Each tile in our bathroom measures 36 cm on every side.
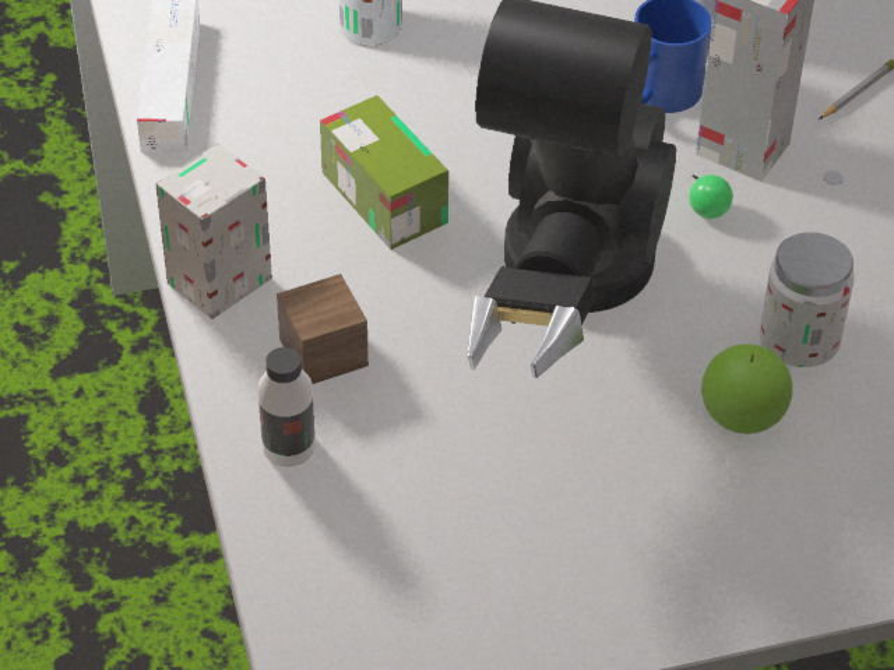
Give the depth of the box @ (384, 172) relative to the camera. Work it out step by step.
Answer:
True span ≈ 9.5 cm
Opposite edges: (349, 202), (419, 139)
Span in pixels = √((419 − 349)² + (202 − 139)²) = 94 px
Focal length ≈ 2300 px
Depth = focal length × true span ÷ span in pixels = 2300 × 9.5 ÷ 94 = 232.4 cm
